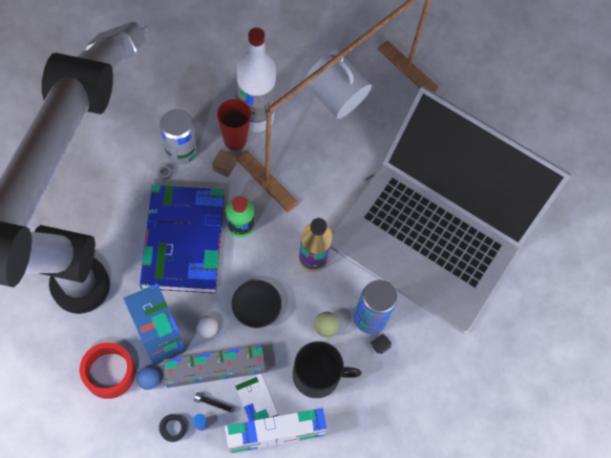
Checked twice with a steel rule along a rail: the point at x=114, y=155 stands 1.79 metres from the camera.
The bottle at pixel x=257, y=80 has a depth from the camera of 1.65 metres.
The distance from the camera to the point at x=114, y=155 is 1.79 metres.
